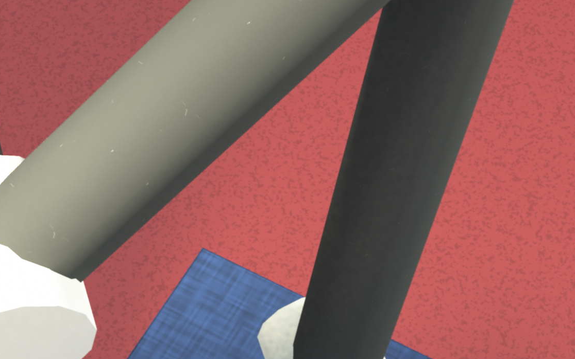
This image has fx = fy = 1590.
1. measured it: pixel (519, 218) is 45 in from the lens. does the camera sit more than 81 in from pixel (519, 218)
No
